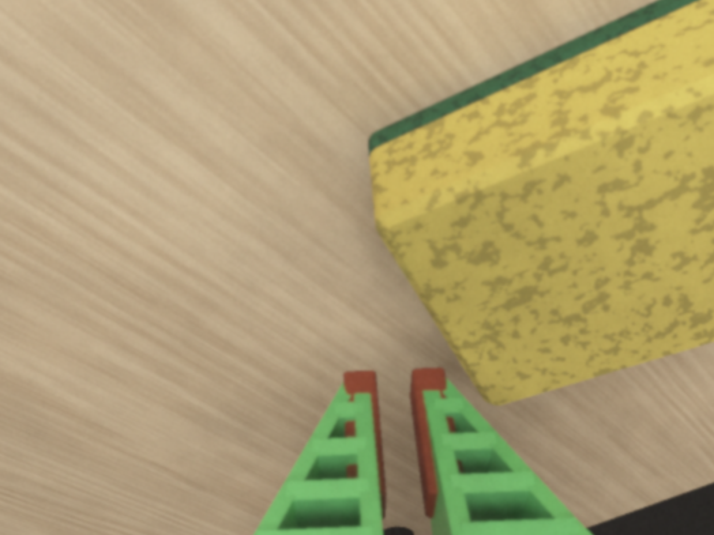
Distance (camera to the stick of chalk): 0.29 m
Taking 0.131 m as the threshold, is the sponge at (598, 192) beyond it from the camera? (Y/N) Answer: N
